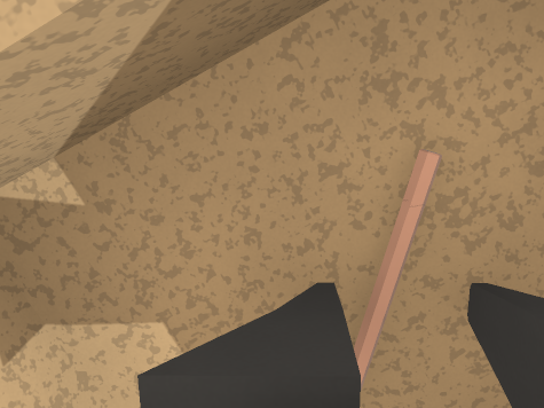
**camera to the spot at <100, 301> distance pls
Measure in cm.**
Around 11.7 cm.

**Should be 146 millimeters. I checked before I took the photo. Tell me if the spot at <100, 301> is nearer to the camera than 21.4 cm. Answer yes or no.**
yes

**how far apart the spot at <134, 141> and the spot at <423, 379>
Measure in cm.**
I get 12.2 cm.

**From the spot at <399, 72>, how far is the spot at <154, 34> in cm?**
7.4 cm

